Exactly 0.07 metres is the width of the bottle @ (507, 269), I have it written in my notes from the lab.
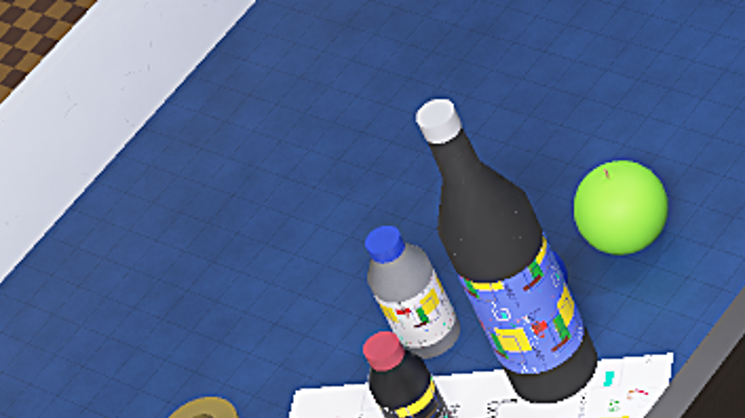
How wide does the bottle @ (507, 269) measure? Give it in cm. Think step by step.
Real size ≈ 7.0 cm (as stated)
Answer: 7.0 cm
